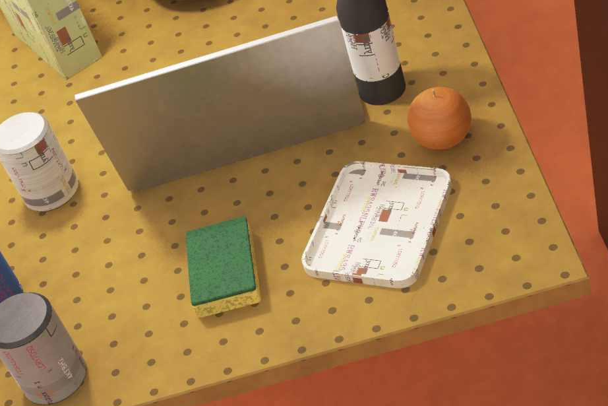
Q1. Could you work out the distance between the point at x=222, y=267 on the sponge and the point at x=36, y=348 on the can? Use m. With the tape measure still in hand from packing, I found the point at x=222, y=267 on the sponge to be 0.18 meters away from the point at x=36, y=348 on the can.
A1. 0.18 meters

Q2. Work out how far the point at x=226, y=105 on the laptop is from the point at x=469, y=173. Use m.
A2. 0.23 meters

